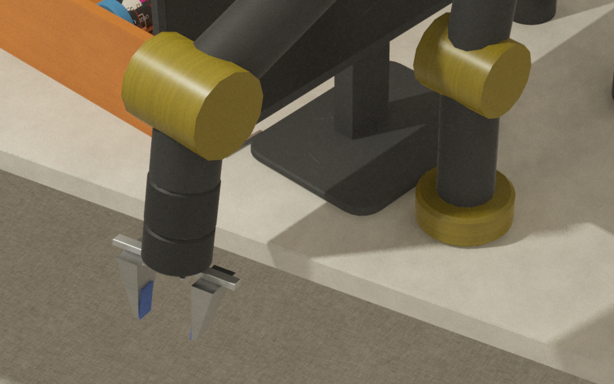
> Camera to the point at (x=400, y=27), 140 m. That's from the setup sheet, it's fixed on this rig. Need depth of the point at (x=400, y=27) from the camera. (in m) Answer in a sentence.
That 140 m doesn't fit this picture. I'd estimate 1.84 m.
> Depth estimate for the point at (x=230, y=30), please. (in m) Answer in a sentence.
I'd estimate 1.39 m.
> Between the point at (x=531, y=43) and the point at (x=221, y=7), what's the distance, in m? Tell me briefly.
Just about 0.52 m.
